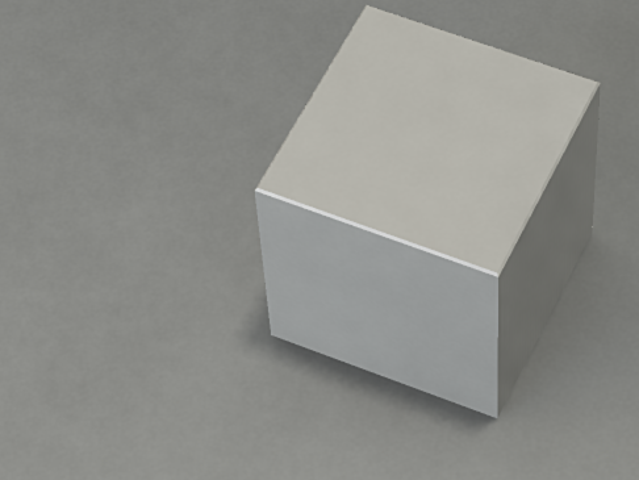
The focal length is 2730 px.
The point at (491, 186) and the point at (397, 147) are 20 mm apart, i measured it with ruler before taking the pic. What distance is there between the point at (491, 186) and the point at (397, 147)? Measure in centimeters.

Straight line: 2 cm.

